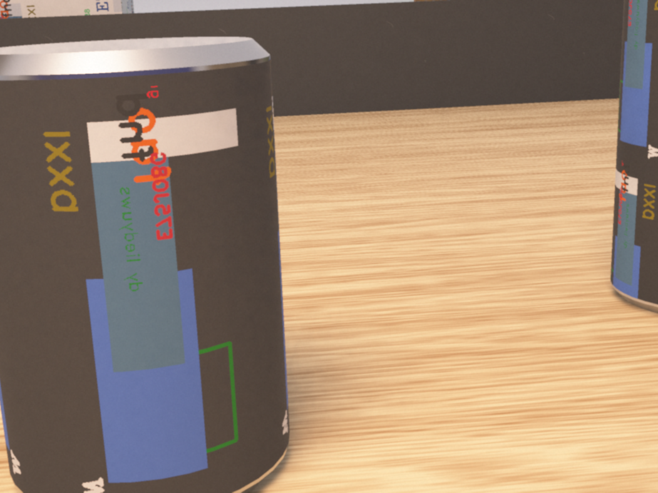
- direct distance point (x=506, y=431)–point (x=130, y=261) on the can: 12 centimetres.
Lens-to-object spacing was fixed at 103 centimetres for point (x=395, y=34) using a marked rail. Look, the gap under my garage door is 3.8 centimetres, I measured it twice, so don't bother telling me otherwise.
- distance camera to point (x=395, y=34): 103 centimetres.
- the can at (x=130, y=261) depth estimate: 21 centimetres.
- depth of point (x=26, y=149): 20 centimetres.
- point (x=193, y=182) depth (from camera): 21 centimetres.
